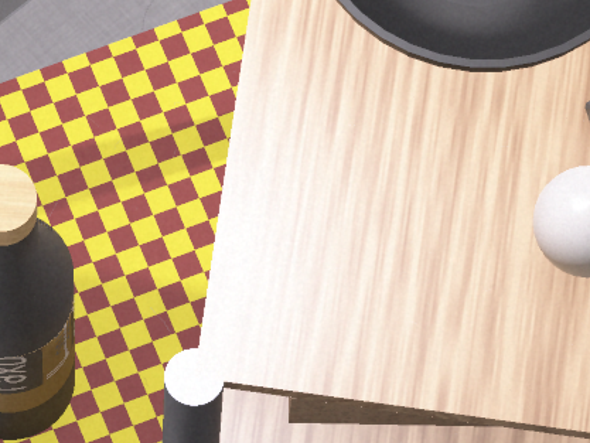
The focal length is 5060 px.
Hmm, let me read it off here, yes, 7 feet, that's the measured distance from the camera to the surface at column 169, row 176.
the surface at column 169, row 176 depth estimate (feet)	7
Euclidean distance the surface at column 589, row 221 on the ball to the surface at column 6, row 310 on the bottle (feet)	1.3
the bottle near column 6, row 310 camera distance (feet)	6.4
